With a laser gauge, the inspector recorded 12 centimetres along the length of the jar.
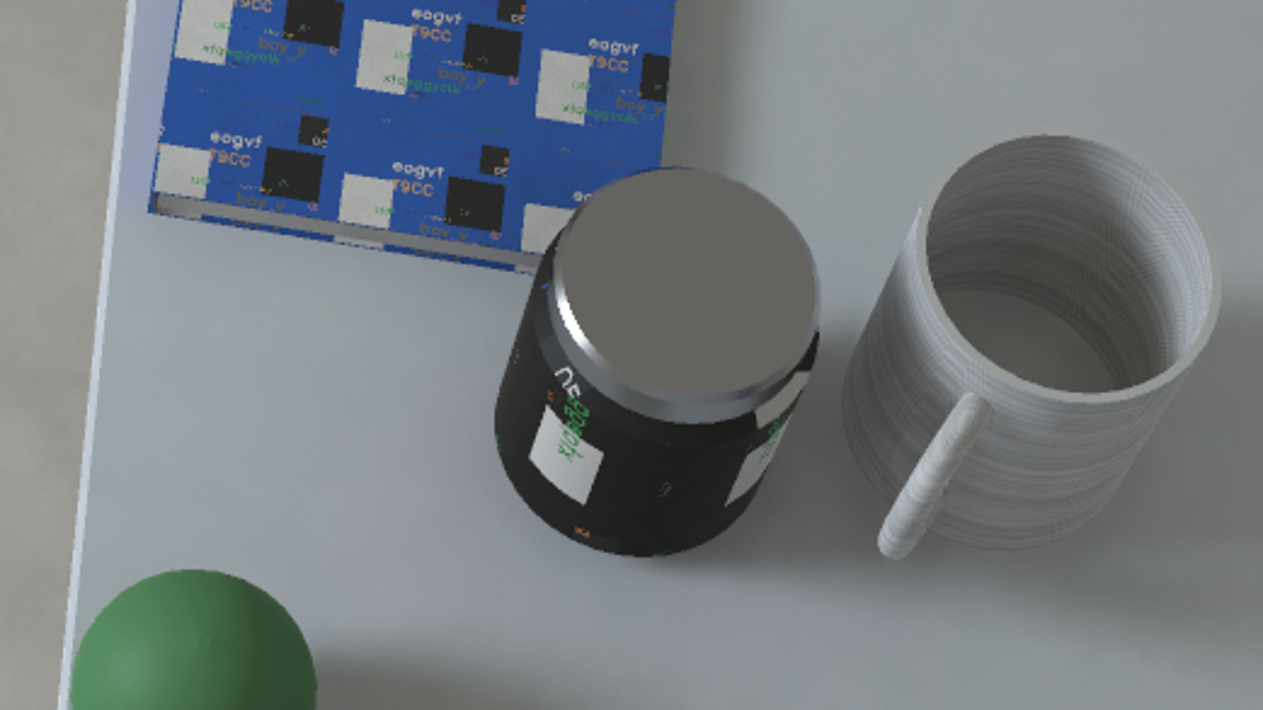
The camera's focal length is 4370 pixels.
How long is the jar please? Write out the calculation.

Actual size: about 12.0 cm (given)
So the length is 12.0 cm.
